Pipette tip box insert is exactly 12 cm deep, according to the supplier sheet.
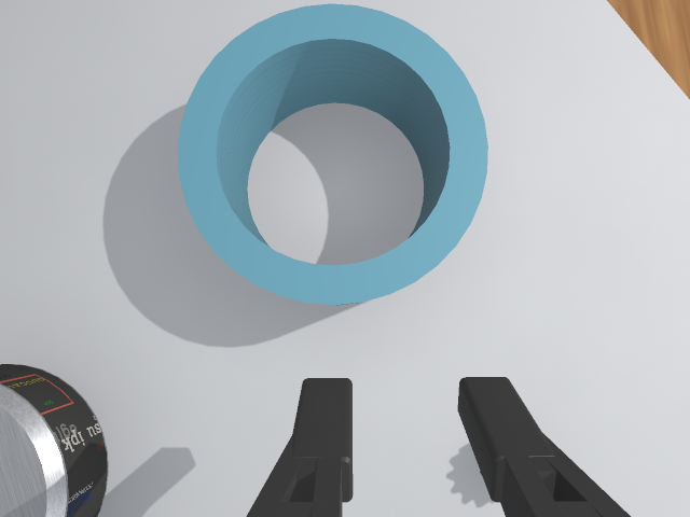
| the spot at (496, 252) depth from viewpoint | 19.2 cm |
